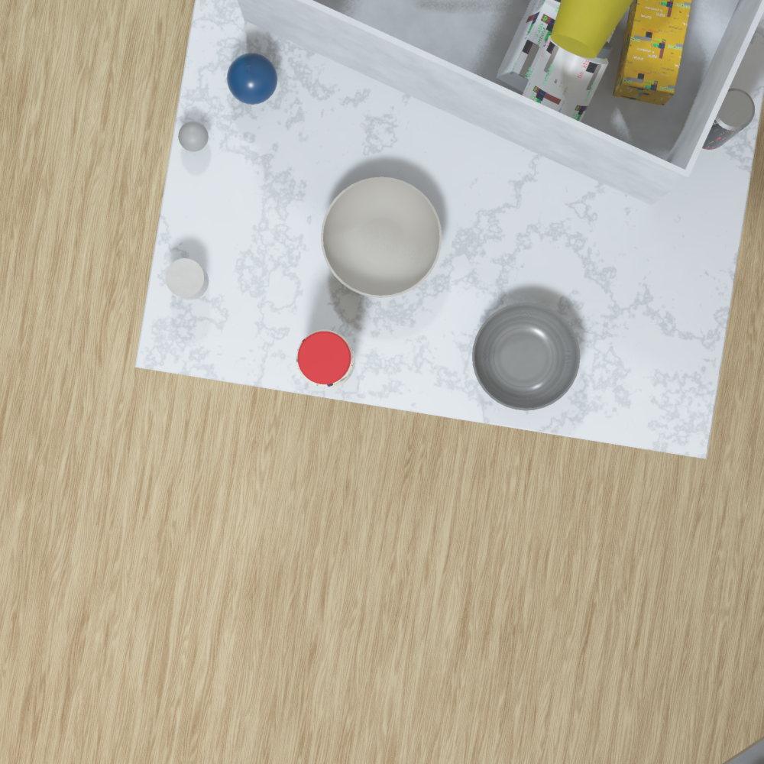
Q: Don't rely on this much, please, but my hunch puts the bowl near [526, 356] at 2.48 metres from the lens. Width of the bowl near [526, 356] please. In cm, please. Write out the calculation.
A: Distance ≈ 178.6 cm
Edges: (488, 394), (564, 318)
Size in the image = √((564 - 488)² + (394 - 318)²) = 107 px
Focal length ≈ 1360 px
Actual size = distance · size in the image / focal length = 178.6 · 107 / 1360 = 14.1 cm
